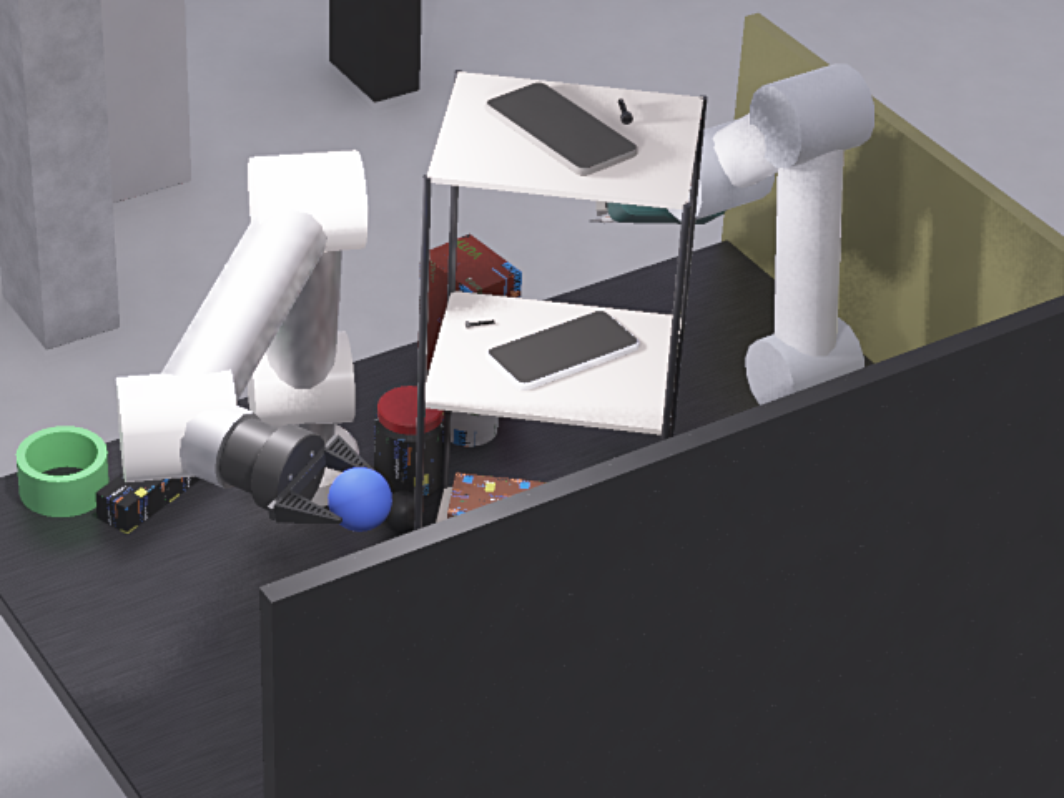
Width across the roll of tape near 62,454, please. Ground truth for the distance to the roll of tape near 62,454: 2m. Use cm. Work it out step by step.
Distance from the camera ≈ 200.0 cm, as given
Edge pixels: (17, 471), (107, 471)
Size in pixels = 107 − 17 = 90 px
Focal length ≈ 2660 px
Real size = distance from the camera × size in pixels / focal length = 200.0 × 90 / 2660 = 6.8 cm
